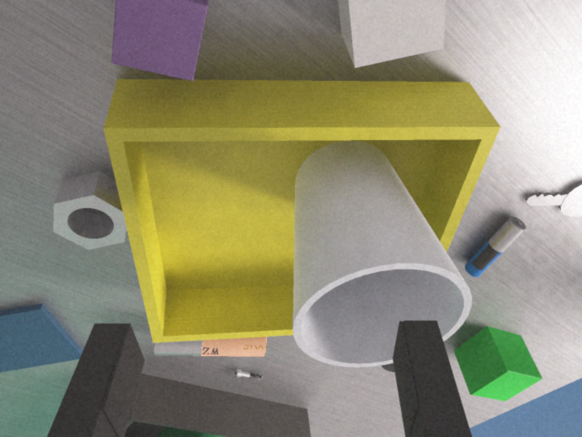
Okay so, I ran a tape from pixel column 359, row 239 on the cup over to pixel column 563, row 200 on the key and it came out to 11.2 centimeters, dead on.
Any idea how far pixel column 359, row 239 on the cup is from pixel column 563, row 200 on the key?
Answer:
11.2 centimeters, going by the figure you gave.
